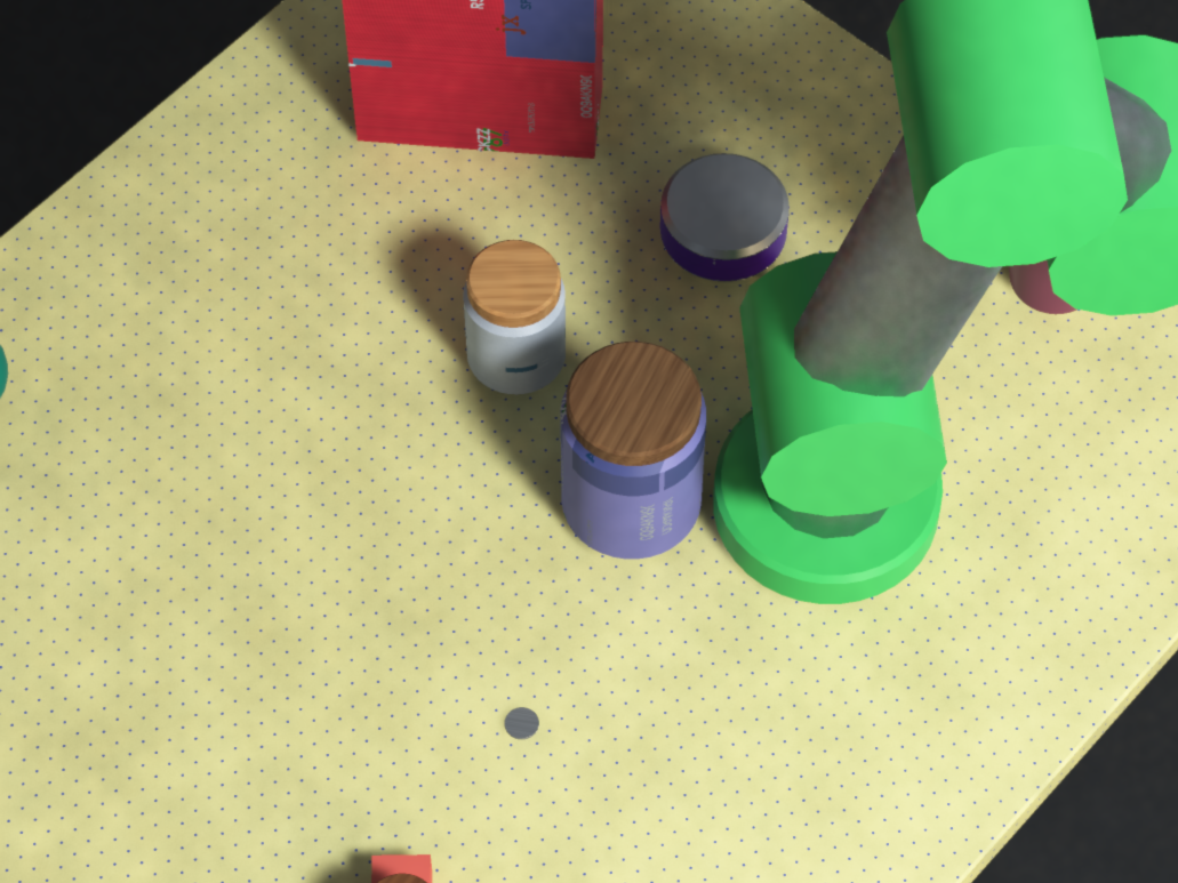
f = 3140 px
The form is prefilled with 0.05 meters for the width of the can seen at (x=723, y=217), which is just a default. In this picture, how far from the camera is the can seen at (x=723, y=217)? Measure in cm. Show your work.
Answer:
Real size ≈ 8.4 cm
Opposite edges: (660, 217), (787, 217)
Size in the image = 787 − 660 = 127 px
Depth = focal length × real size / size in the image = 3140 × 8.4 / 127 = 207.7 cm
